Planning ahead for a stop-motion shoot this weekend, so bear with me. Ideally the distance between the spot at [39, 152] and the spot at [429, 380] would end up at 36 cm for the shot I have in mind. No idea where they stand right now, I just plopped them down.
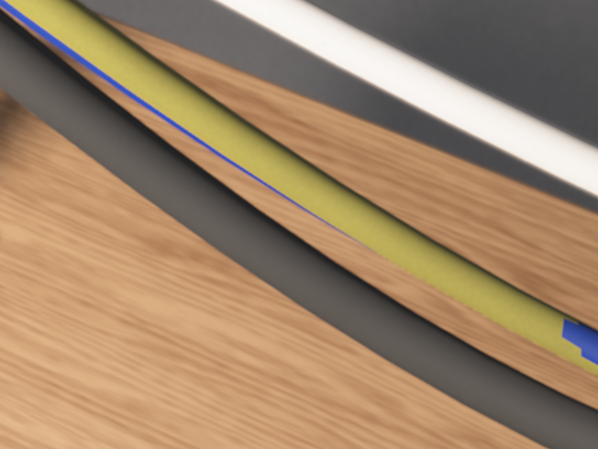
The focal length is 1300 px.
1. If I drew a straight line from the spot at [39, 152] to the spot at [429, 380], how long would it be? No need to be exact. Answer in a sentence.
Taking depth into account, the spot at [39, 152] and the spot at [429, 380] are 27 cm apart.
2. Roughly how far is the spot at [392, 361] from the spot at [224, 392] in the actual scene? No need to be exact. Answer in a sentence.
The straight-line distance between the spot at [392, 361] and the spot at [224, 392] is 19 cm.
